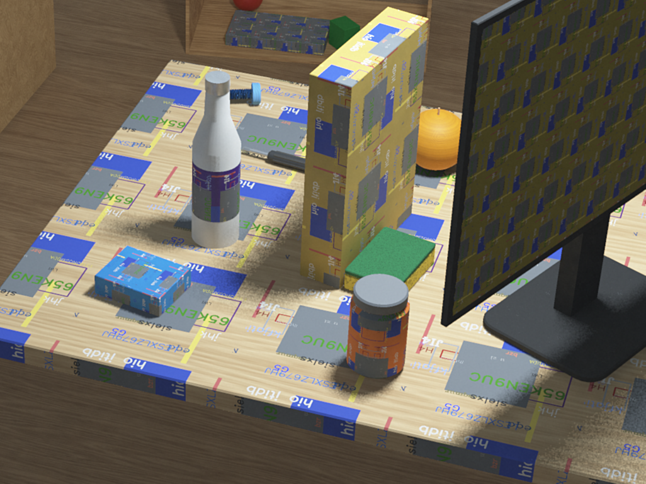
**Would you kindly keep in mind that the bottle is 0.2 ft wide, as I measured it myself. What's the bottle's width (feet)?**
0.2

